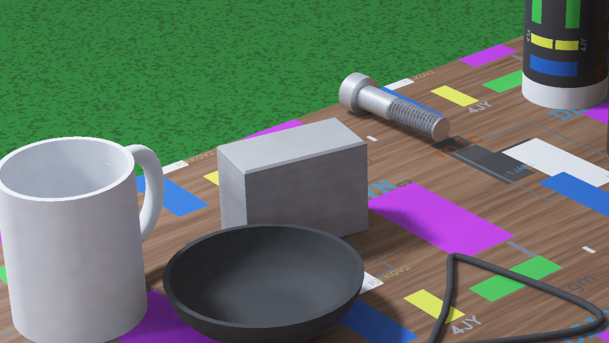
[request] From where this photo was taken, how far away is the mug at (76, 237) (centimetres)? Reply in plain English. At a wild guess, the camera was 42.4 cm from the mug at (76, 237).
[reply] Along the camera's viewing axis, the mug at (76, 237) is 76.8 cm out.
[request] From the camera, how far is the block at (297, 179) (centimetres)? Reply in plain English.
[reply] The camera depth at the block at (297, 179) is 85.3 cm.
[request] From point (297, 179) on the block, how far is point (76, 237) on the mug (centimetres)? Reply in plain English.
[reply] As the crow flies, point (297, 179) on the block to point (76, 237) on the mug is 13.8 cm.
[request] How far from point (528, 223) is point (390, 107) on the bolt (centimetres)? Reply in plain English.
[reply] Point (390, 107) on the bolt and point (528, 223) are 14.1 cm apart.
